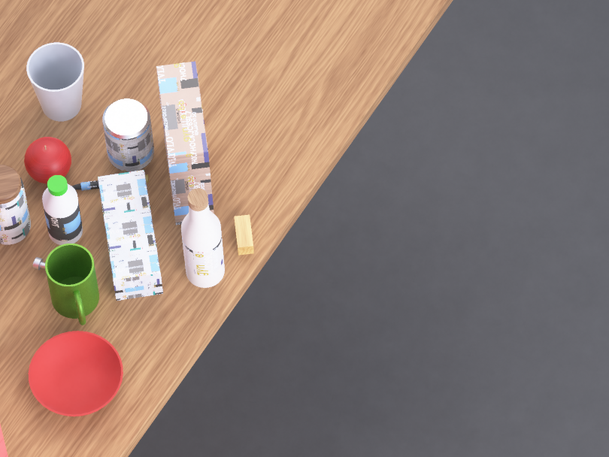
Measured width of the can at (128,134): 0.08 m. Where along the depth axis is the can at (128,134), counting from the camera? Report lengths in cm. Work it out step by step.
Real size = 8.0 cm (as stated)
Opposite edges: (105, 138), (151, 131)
Apparent size = sqrt((151 - 105)^2 + (138 - 131)^2) = 47 px
Focal length ≈ 3170 px
Depth = focal length * real size / apparent size = 3170 * 8.0 / 47 = 539.6 cm
